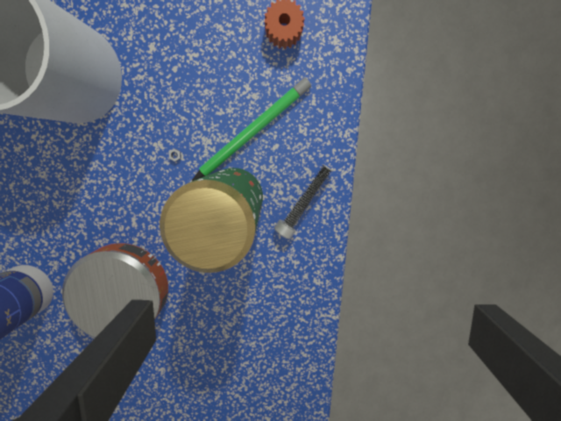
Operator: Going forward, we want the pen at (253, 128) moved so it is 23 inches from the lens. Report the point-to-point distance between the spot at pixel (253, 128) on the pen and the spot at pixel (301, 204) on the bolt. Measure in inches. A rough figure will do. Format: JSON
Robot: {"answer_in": 3}
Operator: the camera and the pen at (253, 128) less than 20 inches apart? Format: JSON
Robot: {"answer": true}
